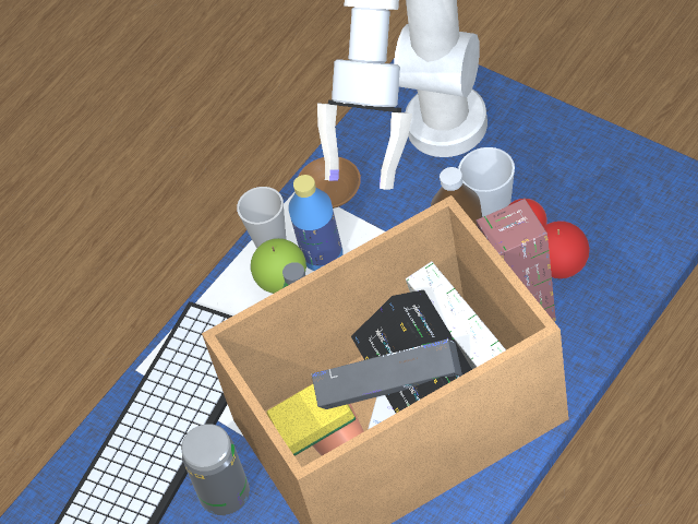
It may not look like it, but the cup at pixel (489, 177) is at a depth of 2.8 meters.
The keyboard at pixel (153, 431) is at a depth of 2.64 meters.
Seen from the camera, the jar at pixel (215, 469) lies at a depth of 2.48 meters.
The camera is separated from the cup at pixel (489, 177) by 2.8 meters.
